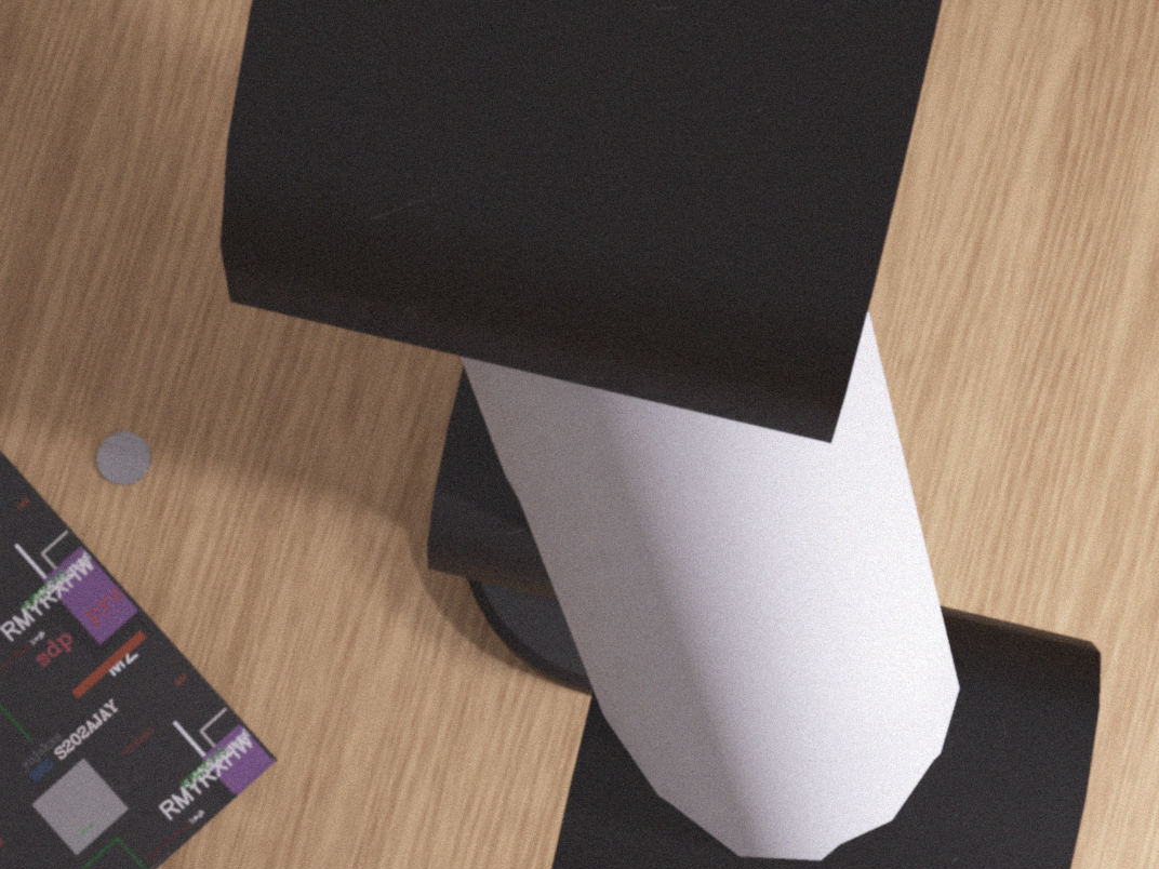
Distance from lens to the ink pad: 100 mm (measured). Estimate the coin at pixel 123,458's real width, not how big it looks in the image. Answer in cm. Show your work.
Depth ≈ 103.2 cm
Edges: (96, 458), (150, 458)
Size in the image = 150 - 96 = 54 px
Focal length ≈ 3010 px
Physical size = depth * size in the image / focal length = 103.2 * 54 / 3010 = 1.9 cm
